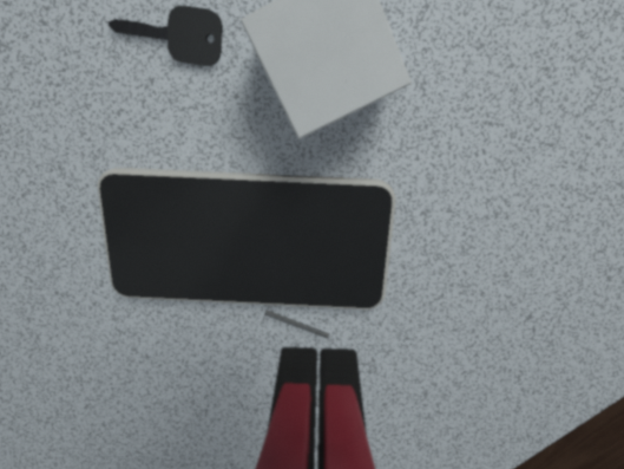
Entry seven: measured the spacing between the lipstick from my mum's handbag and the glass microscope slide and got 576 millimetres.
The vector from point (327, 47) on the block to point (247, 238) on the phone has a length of 108 millimetres.
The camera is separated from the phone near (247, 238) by 205 millimetres.
